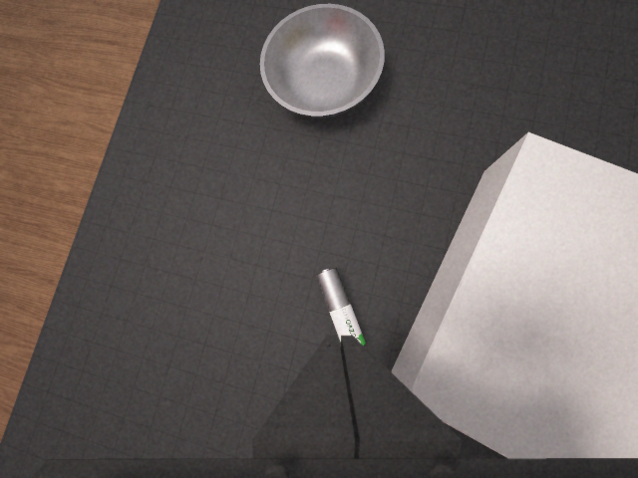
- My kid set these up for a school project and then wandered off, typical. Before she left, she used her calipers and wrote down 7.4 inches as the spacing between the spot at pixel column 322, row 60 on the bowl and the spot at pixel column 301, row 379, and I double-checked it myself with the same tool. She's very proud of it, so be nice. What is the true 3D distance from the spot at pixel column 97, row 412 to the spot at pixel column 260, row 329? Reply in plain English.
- I get 4.1 inches.
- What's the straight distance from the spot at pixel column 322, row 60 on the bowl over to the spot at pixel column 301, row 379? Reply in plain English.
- I get 7.4 inches.
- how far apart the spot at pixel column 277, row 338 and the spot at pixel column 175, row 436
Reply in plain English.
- I get 3 inches.
